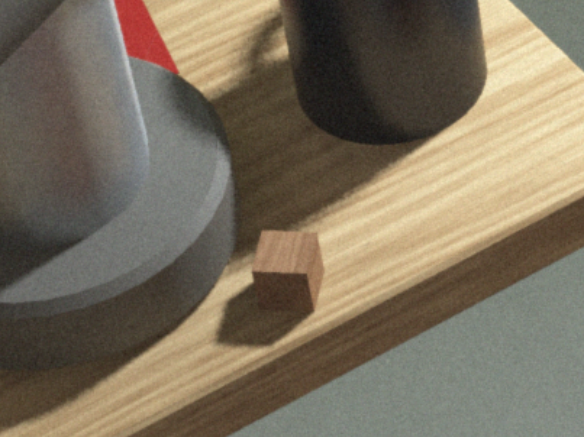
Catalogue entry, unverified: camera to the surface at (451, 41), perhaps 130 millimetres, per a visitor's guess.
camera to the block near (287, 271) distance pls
1085 millimetres
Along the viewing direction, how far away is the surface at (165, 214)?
1092 millimetres
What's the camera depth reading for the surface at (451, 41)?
1130 millimetres
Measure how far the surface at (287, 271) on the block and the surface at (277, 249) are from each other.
12 millimetres
